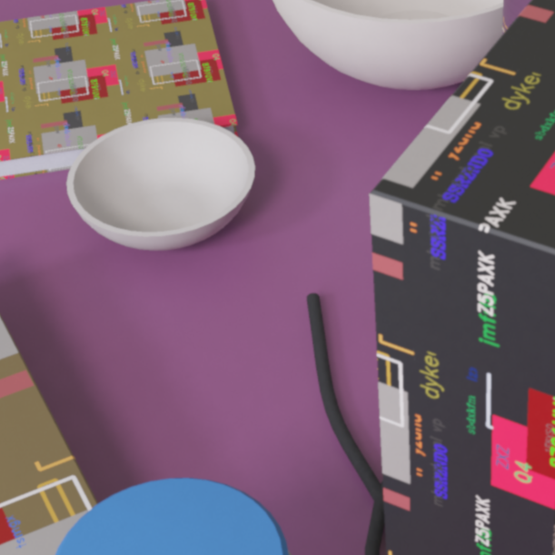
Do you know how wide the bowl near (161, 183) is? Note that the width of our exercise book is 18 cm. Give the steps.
Distance ~ 81.2 cm
Edge pixels: (67, 184), (251, 184)
Span in the image = 251 - 67 = 184 px
Focal length ~ 1690 px
Actual span = distance * span in the image / focal length = 81.2 * 184 / 1690 = 8.8 cm
